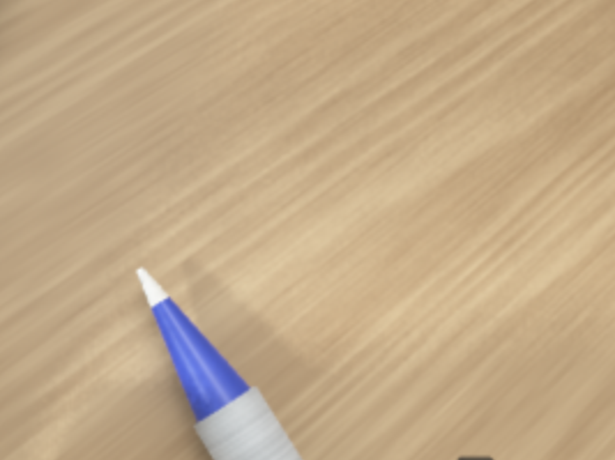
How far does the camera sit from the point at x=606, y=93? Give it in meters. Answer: 0.236
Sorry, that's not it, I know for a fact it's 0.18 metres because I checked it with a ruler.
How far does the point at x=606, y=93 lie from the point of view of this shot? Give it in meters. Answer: 0.18
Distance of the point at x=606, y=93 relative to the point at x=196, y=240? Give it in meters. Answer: 0.106
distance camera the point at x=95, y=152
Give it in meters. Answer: 0.141
